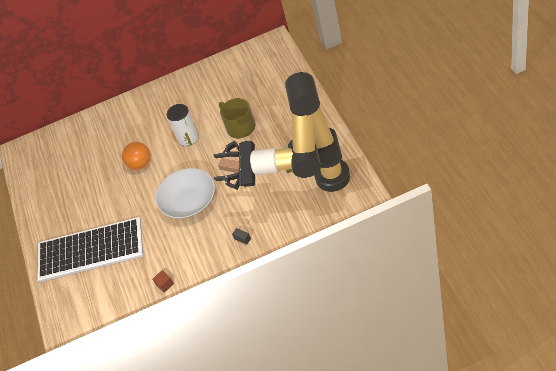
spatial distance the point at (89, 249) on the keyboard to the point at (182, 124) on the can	0.44 m
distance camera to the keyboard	2.36 m
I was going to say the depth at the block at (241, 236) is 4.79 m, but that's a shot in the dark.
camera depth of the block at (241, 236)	2.27 m
